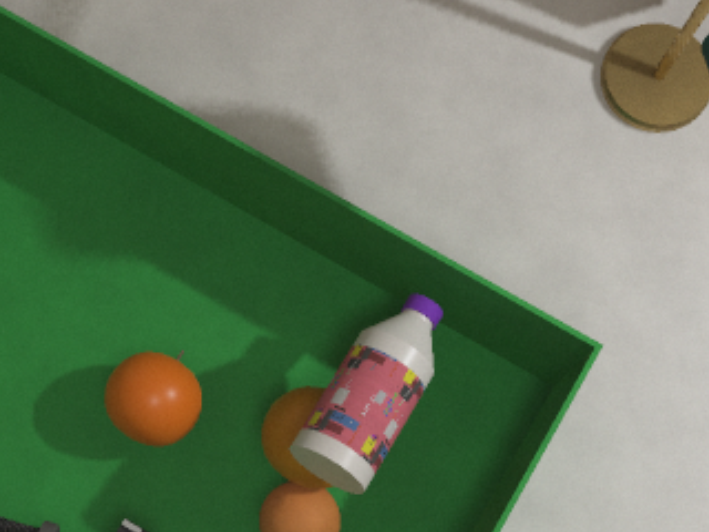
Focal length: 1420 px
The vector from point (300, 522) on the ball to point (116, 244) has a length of 11.8 in.
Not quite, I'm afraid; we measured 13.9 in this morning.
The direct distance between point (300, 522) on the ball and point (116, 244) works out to 13.9 in.
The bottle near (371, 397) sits 48.1 in from the camera.
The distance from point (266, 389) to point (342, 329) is 3.9 in.
